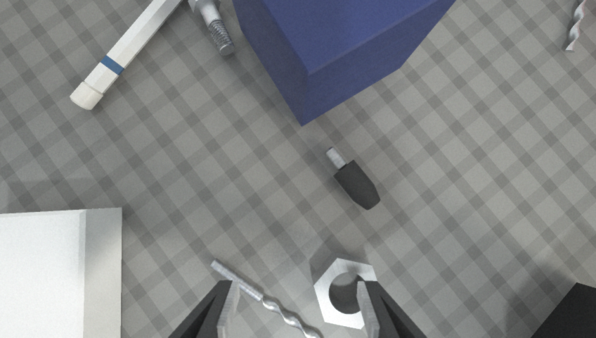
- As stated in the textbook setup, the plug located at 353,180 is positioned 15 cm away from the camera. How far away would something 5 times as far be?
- 75 cm.
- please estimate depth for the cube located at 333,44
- 9.8 cm.
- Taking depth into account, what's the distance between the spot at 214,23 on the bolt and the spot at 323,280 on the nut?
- 15.6 cm.
